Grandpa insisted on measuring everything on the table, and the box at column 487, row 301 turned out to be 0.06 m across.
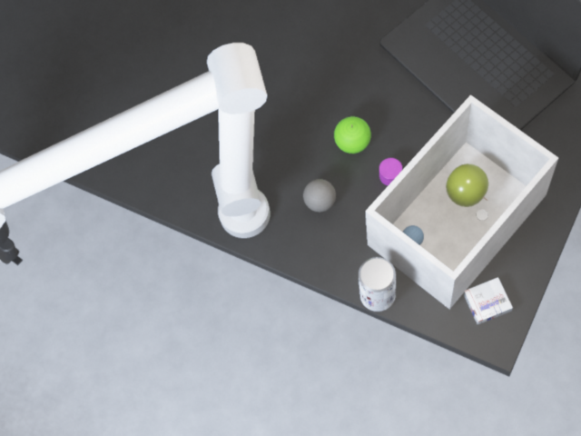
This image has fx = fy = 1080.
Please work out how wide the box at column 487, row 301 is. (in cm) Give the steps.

Real size ≈ 6.0 cm (as stated)
No estimate is needed, so the answer is 6.0 cm.
